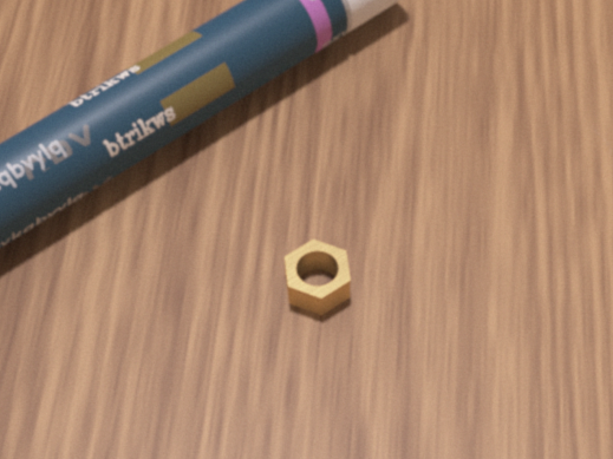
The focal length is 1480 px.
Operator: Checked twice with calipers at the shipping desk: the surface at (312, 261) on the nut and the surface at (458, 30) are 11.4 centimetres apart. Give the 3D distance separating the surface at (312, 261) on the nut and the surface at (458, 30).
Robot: 11.4 centimetres
